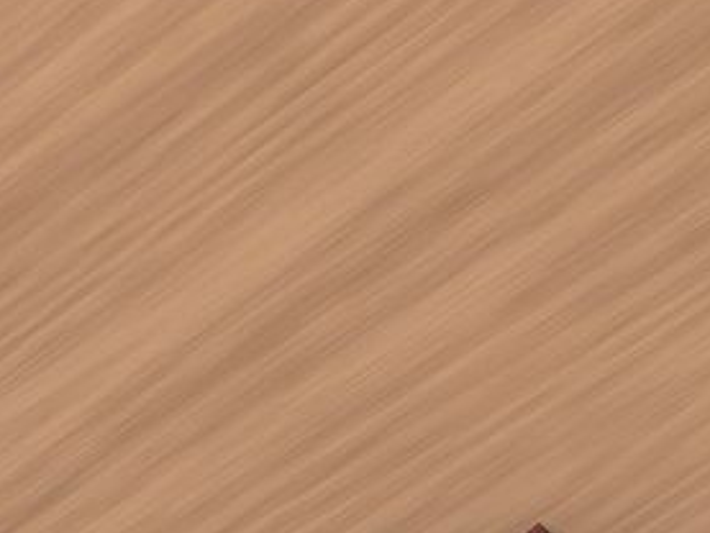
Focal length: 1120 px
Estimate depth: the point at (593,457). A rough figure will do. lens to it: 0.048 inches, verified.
About 9 inches, going by the photo. Is 0.048 inches a typo?
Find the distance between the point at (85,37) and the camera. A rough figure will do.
around 8 inches
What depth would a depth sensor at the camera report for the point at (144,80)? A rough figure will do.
around 8 inches
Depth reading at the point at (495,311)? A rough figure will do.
around 9 inches
